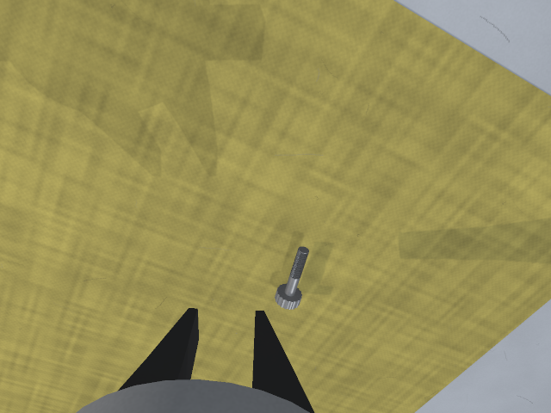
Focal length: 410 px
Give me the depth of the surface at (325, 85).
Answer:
Approximately 147 mm
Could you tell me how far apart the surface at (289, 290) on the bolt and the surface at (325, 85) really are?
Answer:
Approximately 91 mm
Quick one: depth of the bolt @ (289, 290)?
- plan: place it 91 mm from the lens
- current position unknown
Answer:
Approximately 187 mm
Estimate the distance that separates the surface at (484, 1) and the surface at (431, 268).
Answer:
Approximately 112 mm
